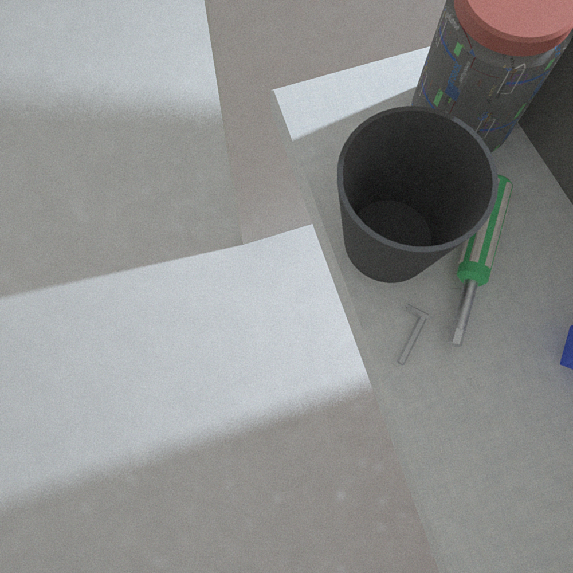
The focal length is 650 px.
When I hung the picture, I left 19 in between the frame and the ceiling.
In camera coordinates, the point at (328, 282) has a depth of 46 in.
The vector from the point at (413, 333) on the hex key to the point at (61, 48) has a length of 46 in.
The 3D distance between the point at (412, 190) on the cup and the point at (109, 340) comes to 33 in.
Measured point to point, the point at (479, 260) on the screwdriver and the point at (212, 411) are 30 in apart.
